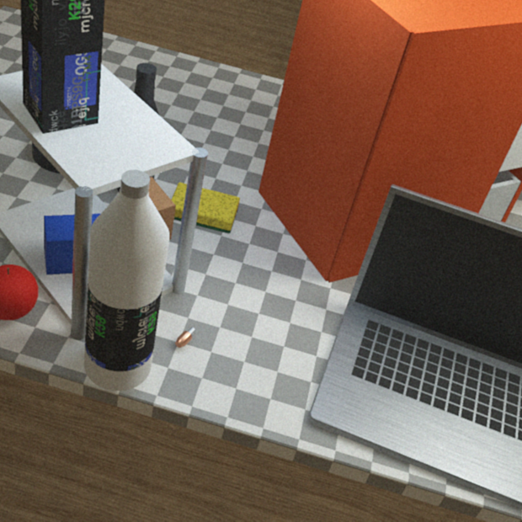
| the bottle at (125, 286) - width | 0.084 metres |
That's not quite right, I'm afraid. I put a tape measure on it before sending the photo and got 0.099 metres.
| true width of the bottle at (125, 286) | 0.099 metres |
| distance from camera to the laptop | 1.305 metres |
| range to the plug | 1.221 metres |
